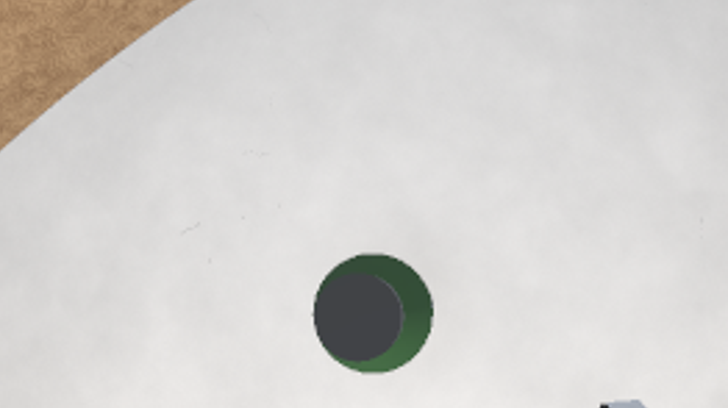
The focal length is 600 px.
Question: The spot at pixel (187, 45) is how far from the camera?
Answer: about 40 cm

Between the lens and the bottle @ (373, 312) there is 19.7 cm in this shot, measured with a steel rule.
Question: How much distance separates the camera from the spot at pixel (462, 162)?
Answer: about 36.5 cm

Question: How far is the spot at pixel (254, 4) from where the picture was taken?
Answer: about 39.9 cm

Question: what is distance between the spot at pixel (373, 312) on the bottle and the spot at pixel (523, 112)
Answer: about 21.6 cm

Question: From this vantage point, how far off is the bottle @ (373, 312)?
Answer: 19.7 cm

